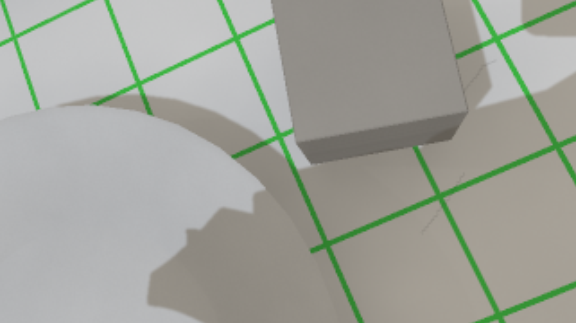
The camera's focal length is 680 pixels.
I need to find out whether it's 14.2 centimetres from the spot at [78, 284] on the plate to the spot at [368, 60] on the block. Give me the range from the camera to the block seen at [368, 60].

16.4 centimetres.

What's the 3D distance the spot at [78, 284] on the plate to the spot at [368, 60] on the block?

11.1 centimetres.

